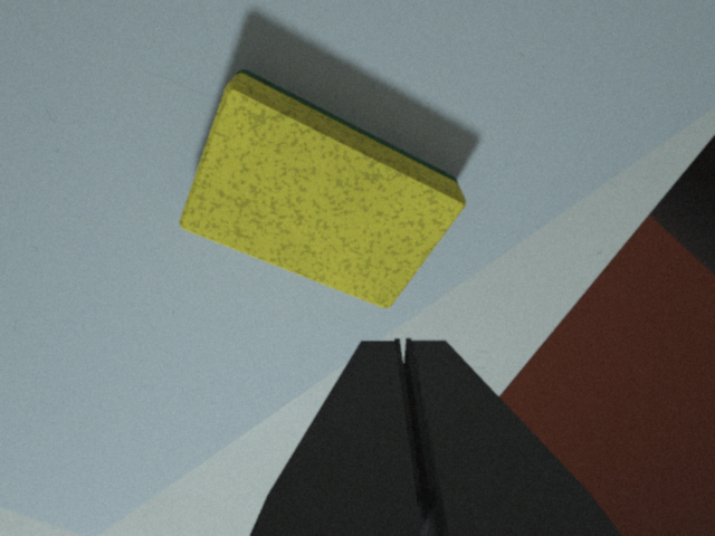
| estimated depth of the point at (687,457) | 203.4 cm |
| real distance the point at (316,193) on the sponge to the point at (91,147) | 10.6 cm |
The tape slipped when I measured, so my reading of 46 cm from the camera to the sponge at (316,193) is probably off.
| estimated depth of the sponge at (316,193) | 19.8 cm |
